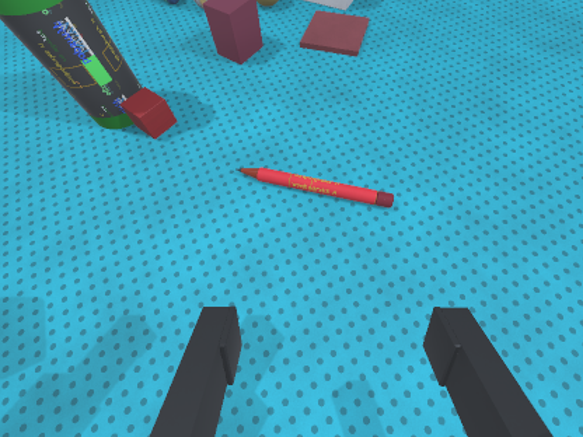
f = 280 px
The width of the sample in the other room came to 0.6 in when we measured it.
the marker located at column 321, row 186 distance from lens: 8.7 in
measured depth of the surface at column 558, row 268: 7.6 in
